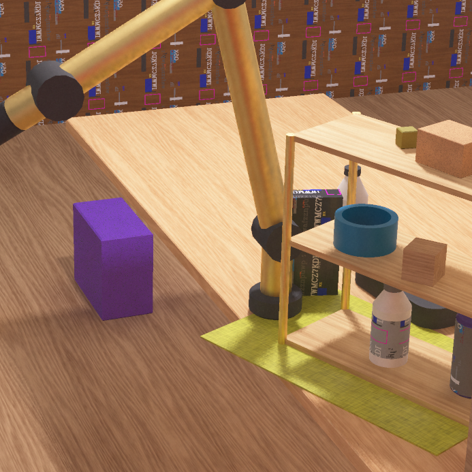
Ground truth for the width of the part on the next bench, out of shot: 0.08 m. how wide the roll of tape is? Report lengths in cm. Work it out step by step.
Distance from the camera: about 217.5 cm
Endpoints: (333, 228), (396, 232)
Span in the image = sqrt((396 - 333)^2 + (232 - 228)^2) = 63 px
Focal length: about 1440 px
Actual span = distance from the camera * span in the image / focal length = 217.5 * 63 / 1440 = 9.5 cm
